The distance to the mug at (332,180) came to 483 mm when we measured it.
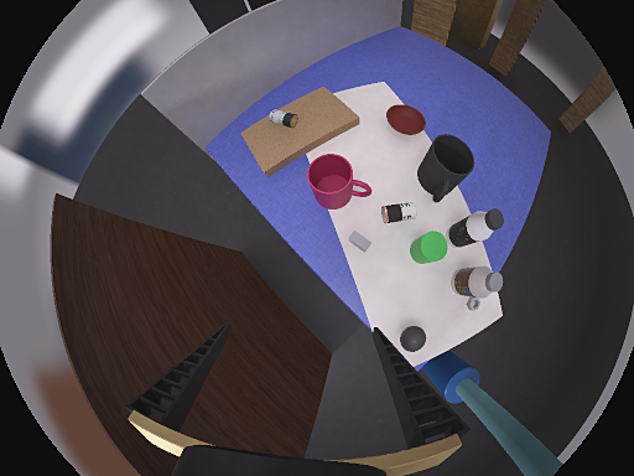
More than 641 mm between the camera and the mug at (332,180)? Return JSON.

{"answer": false}

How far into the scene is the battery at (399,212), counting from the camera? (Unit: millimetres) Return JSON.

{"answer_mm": 412}

